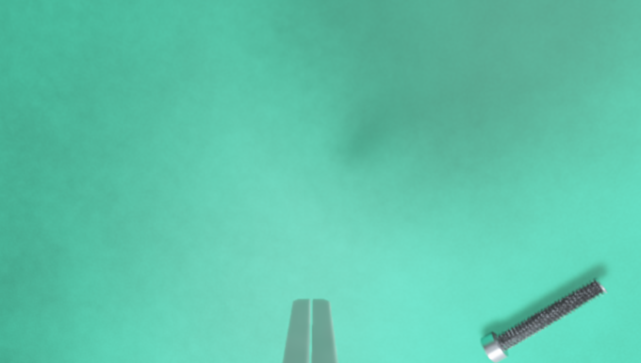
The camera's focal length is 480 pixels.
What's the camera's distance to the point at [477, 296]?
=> approximately 16.5 cm
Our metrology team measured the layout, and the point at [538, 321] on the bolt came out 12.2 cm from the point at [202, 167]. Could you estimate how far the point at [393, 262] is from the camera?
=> approximately 16.3 cm
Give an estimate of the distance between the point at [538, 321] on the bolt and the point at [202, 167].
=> 12.2 cm
